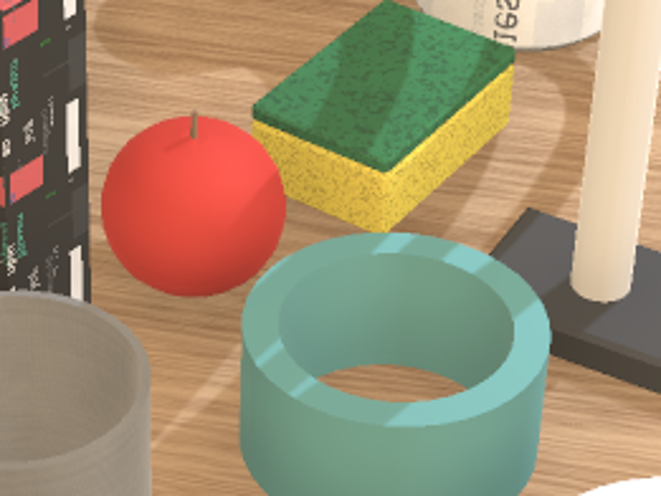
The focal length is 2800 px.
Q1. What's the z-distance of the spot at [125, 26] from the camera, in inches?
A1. about 44.1 inches

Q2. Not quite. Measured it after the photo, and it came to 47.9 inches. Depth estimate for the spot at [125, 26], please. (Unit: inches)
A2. 47.9 inches

